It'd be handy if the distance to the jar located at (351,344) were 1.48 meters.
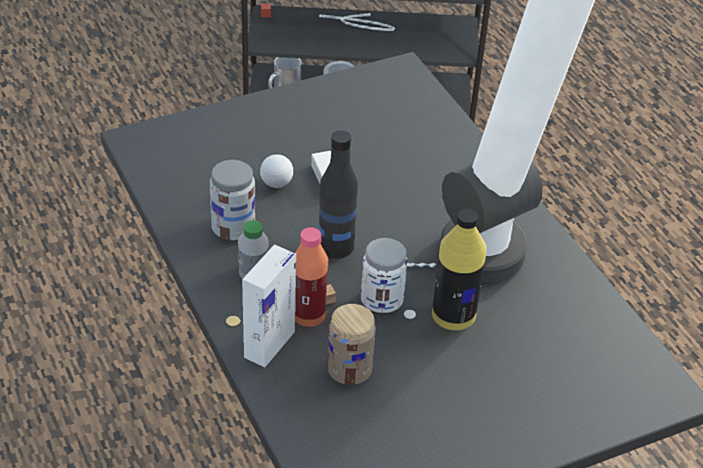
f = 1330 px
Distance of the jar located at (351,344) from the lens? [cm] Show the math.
Physical span ≈ 6.5 cm
Opposite edges: (328, 343), (373, 345)
Span in pixels = √((373 - 328)² + (345 - 343)²) = 45 px
Distance from the camera = focal length · physical span / span in pixels = 1330 · 6.5 / 45 = 192.1 cm
